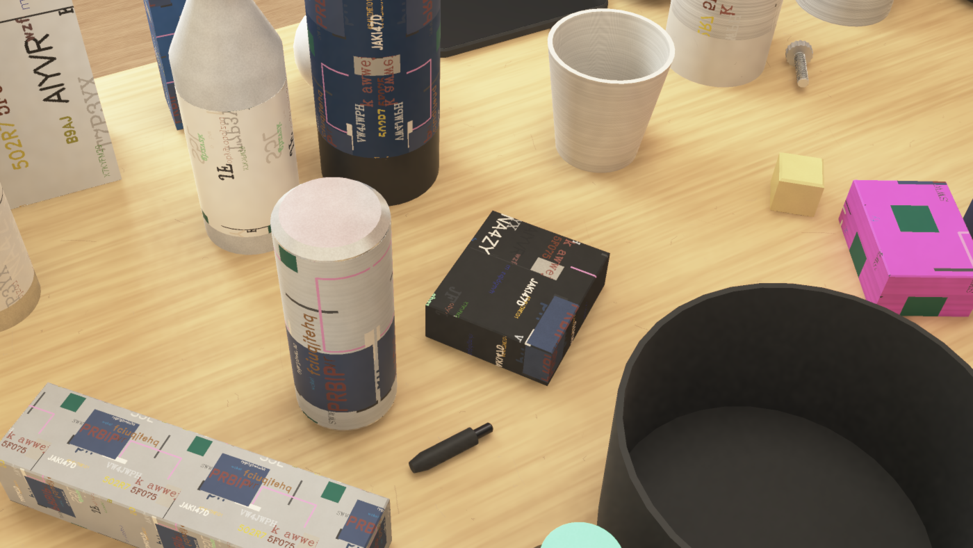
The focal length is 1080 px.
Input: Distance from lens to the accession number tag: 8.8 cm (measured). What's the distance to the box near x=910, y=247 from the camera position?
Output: Close to 61.6 cm.
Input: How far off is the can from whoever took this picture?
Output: It's roughly 47.9 cm from the lens.
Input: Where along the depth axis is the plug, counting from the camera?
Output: Looks like 54.1 cm.
